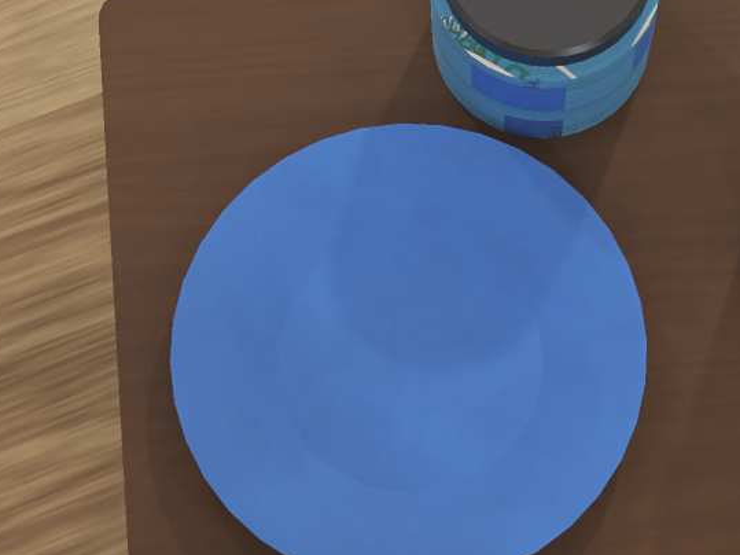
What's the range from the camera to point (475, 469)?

About 1.081 metres

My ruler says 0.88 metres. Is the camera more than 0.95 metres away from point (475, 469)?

Nope

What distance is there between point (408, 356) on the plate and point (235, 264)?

About 0.061 metres

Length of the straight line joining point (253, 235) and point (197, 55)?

About 0.067 metres

